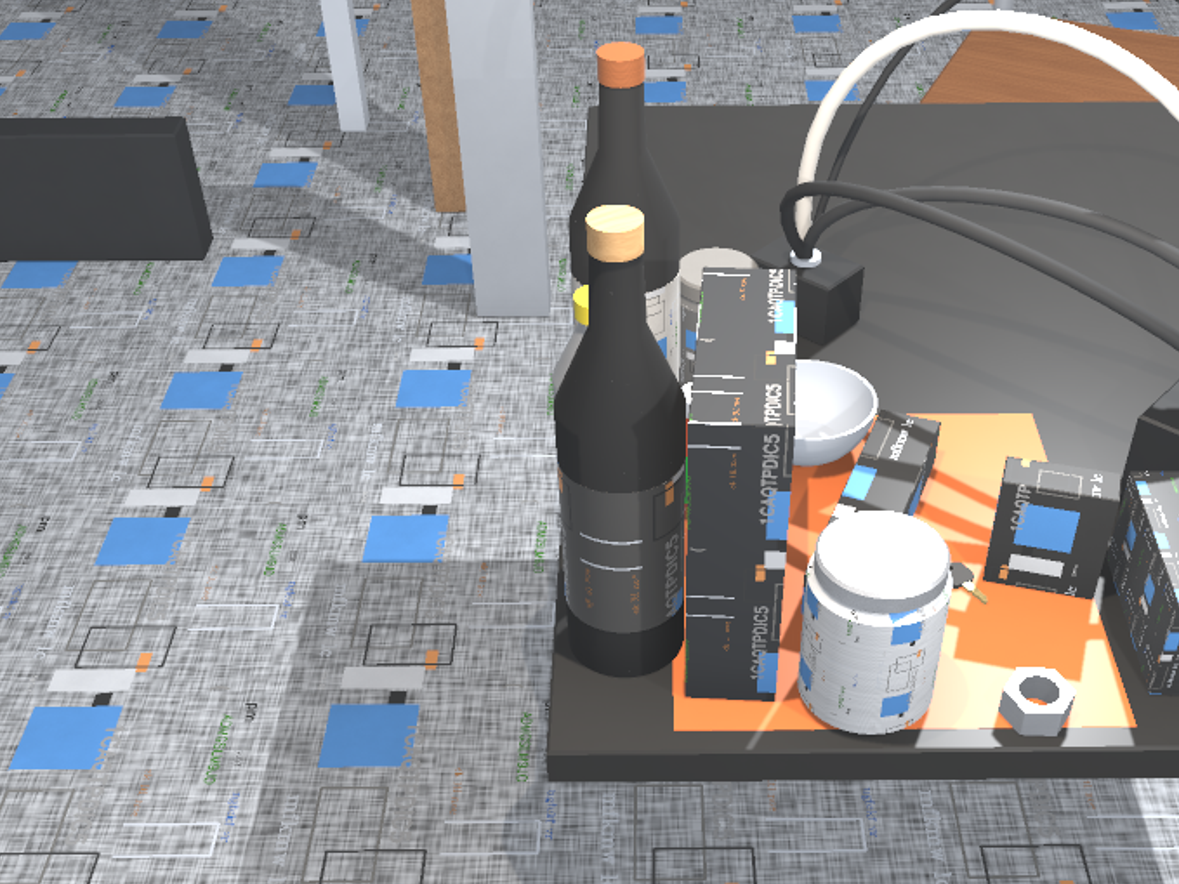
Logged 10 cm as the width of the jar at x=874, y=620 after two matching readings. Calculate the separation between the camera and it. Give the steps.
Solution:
Real size = 10.0 cm (given)
Opposite edges: (804, 610), (942, 633)
Size in pixels = sqrt((942 - 804)^2 + (633 - 610)^2) = 140 px
Focal length ≈ 1450 px
Depth = focal length * real size / size in pixels = 1450 * 10.0 / 140 = 103.6 cm
